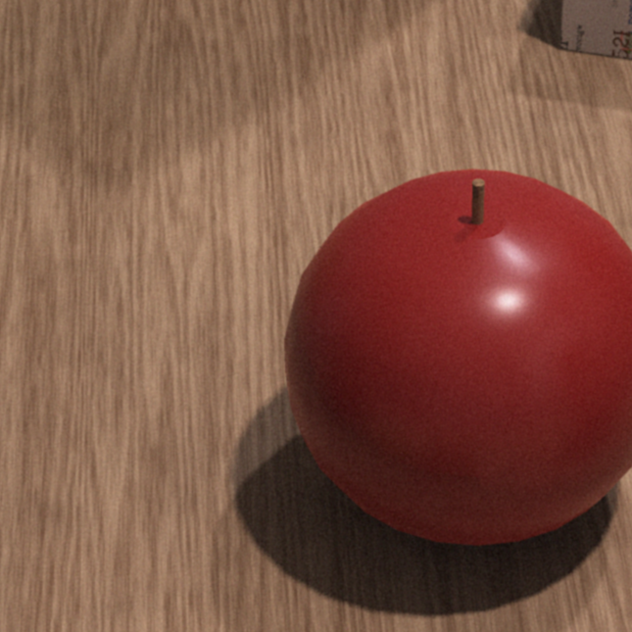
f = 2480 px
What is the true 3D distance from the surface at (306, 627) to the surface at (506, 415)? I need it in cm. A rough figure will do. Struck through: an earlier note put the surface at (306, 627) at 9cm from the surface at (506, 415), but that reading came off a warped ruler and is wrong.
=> 7
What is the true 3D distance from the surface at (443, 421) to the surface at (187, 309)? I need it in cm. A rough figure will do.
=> 13
